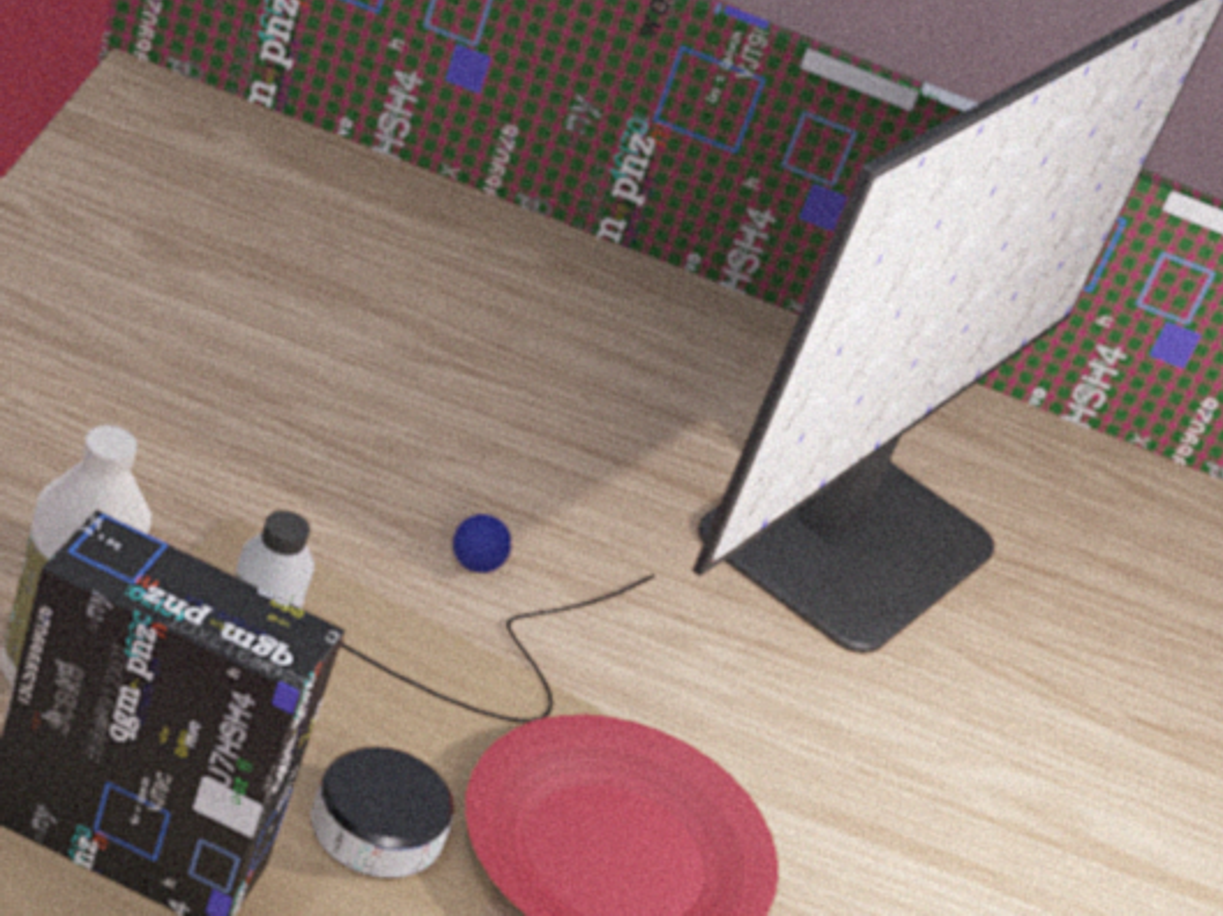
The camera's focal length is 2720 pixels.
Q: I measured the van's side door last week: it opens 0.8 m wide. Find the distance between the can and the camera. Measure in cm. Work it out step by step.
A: Physical size ≈ 8.3 cm
Edge pixels: (317, 790), (444, 832)
Size in pixels = √((444 − 317)² + (832 − 790)²) = 134 px
Depth = focal length × physical size ÷ size in pixels = 2720 × 8.3 ÷ 134 = 168.5 cm
